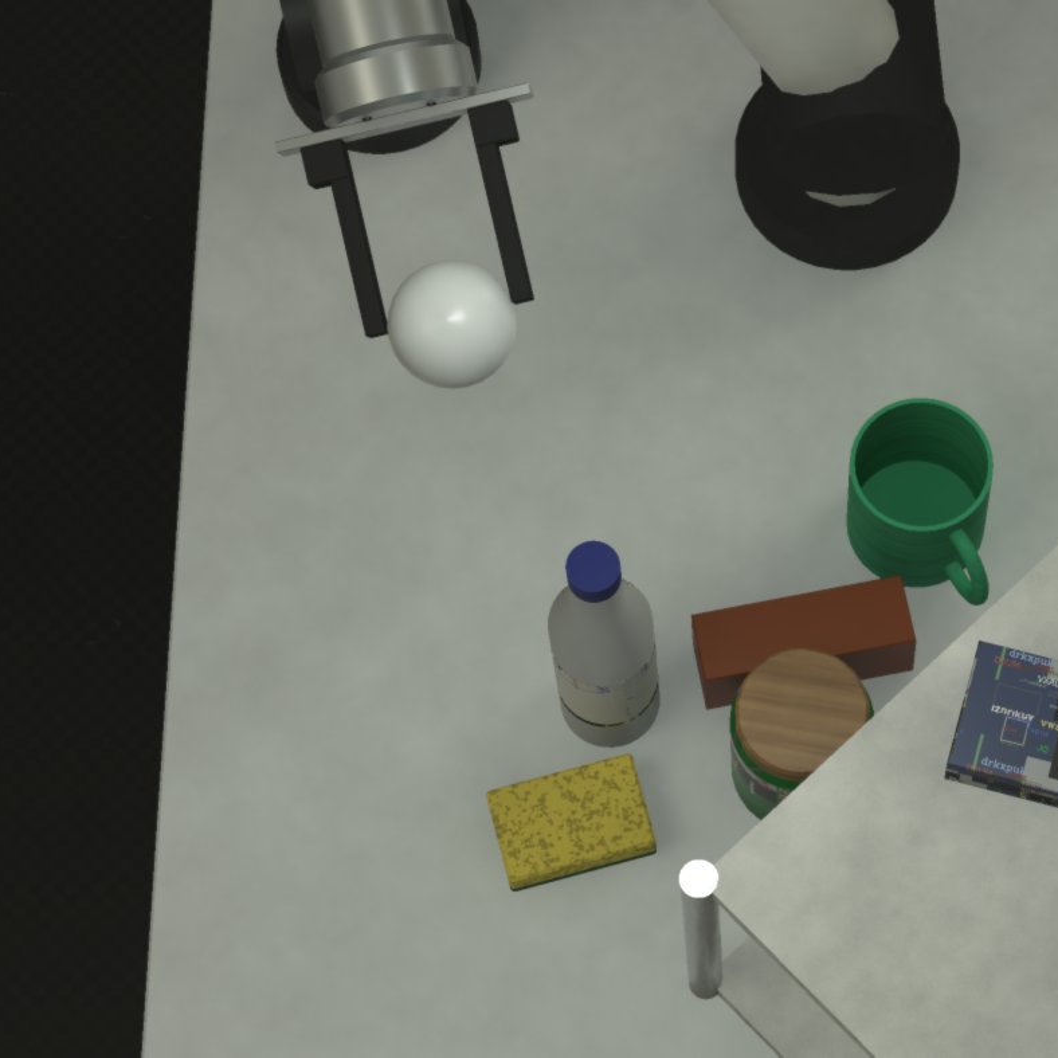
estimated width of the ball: 0.07 metres
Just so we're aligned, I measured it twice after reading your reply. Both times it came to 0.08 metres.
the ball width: 0.08 metres
